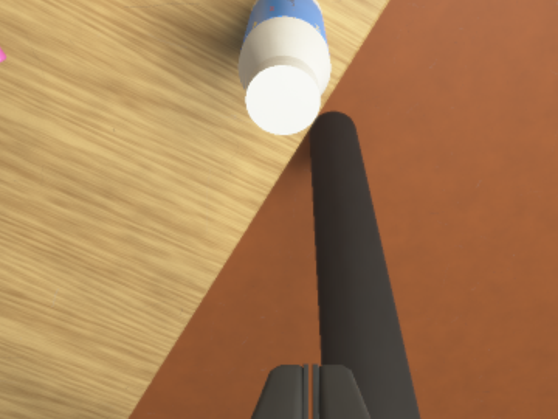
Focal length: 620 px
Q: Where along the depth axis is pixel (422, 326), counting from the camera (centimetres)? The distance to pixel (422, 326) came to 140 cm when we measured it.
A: 140 centimeters
